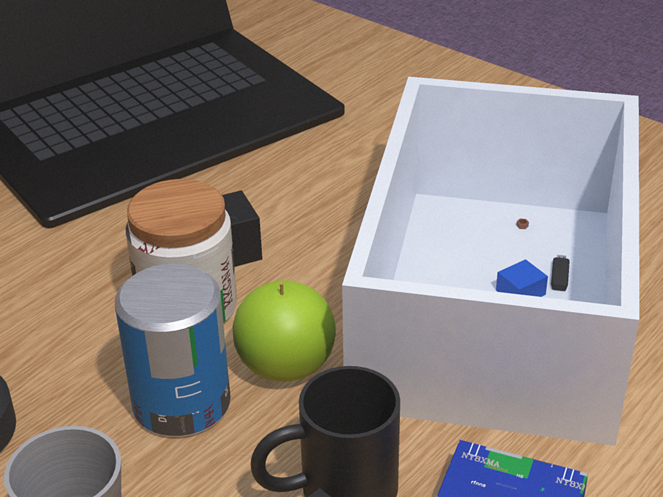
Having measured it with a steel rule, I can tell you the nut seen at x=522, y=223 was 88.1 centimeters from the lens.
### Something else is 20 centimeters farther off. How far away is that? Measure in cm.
108.1 centimeters

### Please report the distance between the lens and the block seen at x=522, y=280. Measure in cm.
80.7 centimeters

